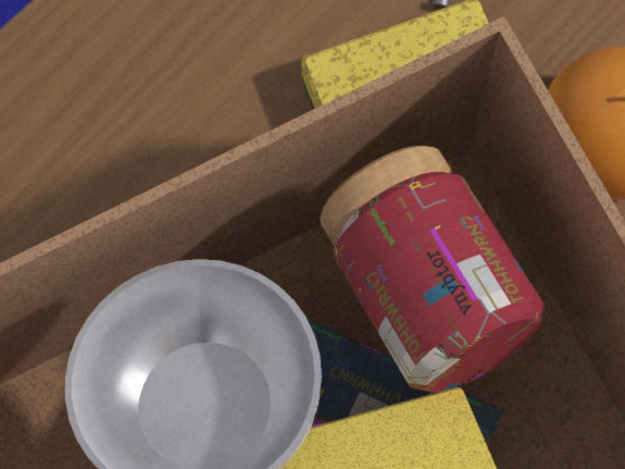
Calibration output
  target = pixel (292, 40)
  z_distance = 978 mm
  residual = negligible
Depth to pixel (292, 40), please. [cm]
97.8 cm
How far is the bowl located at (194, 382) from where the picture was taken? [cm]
81.5 cm
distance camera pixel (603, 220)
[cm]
78.2 cm
